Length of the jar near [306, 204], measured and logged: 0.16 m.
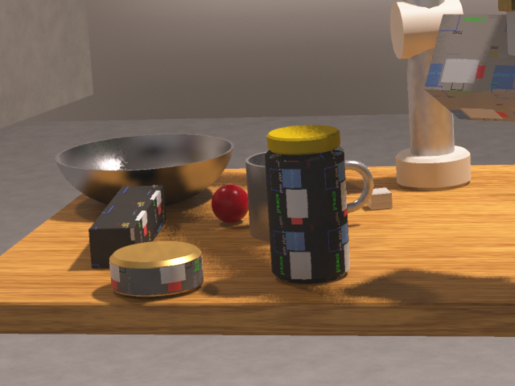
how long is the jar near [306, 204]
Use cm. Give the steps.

Actual size = 16.0 cm (as stated)
No estimate is needed, so the answer is 16.0 cm.
